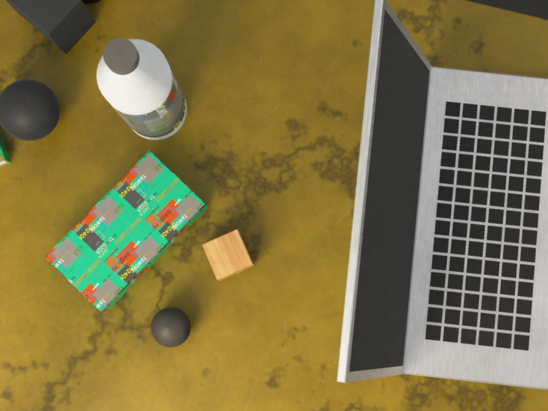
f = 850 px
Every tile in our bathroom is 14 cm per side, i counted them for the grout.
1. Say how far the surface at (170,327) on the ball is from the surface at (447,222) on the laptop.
about 31.9 cm
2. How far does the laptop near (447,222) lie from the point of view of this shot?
about 92.9 cm
